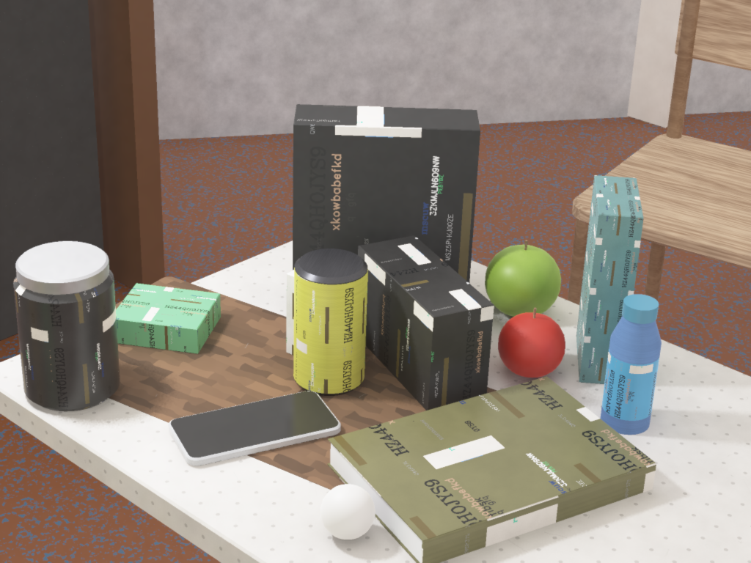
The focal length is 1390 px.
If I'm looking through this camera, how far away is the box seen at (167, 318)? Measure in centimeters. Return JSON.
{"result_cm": 133.9}
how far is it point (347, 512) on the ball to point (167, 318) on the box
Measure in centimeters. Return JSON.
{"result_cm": 35.5}
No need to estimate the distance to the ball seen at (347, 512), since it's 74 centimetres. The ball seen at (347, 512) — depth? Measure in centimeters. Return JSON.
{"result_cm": 74}
